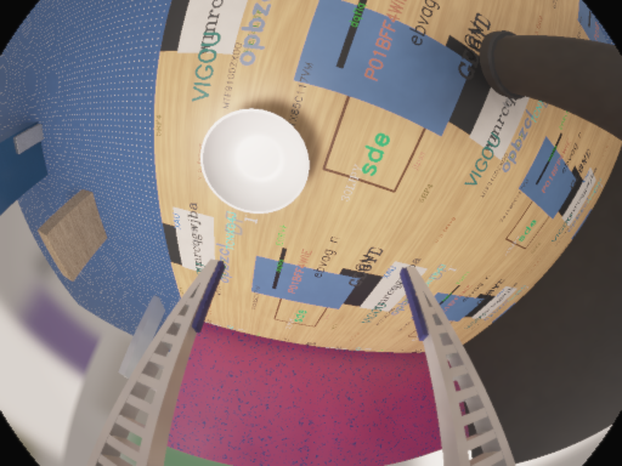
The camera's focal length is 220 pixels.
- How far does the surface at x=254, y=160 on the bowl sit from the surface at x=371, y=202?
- 157 millimetres
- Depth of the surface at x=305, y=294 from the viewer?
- 414 millimetres
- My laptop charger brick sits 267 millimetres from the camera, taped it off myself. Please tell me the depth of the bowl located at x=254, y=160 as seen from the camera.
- 251 millimetres
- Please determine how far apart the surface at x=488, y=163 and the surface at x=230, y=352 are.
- 688 millimetres
